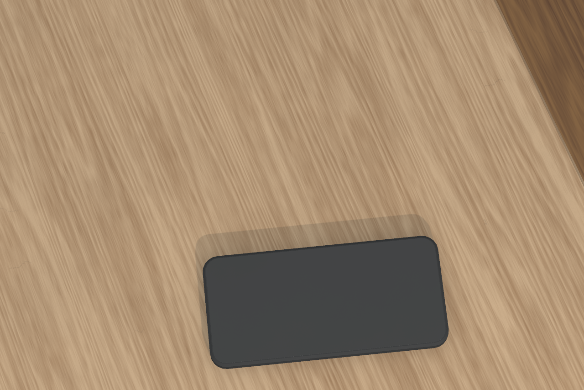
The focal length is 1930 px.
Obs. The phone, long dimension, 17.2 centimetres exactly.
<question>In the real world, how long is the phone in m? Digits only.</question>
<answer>0.172</answer>
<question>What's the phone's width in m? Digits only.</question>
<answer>0.084</answer>
